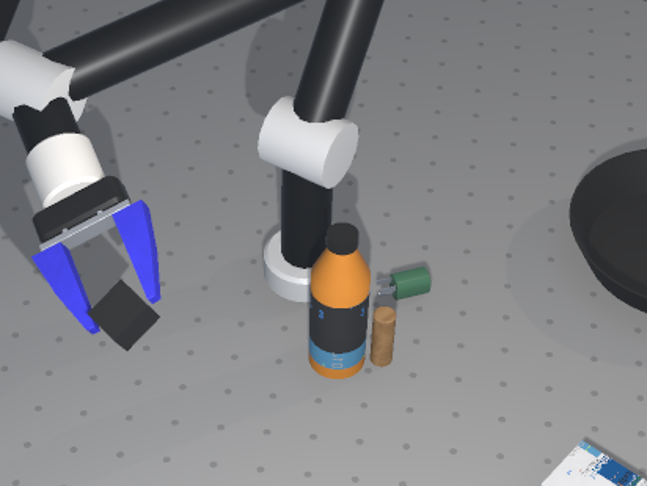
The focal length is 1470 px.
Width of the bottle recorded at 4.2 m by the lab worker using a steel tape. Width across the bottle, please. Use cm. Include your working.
4.2 m can't be right, so I'll go by the picture.
Distance from the camera ≈ 138.8 cm
Endpoints: (309, 298), (367, 302)
Size in the image = sqrt((367 - 309)^2 + (302 - 298)^2) = 58 px
Actual size = distance from the camera * size in the image / focal length = 138.8 * 58 / 1470 = 5.5 cm
